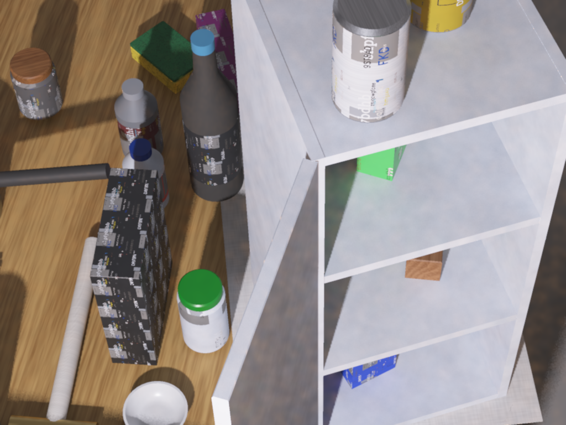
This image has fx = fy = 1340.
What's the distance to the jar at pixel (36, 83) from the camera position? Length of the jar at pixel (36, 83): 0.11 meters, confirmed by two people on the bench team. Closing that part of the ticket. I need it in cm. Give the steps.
Real span ≈ 11.0 cm (from the question)
Edge pixels: (26, 48), (44, 119)
Span in the image = sqrt((44 - 26)^2 + (119 - 48)^2) = 73 px
Distance from the camera = focal length * real span / span in the image = 1340 * 11.0 / 73 = 201.9 cm
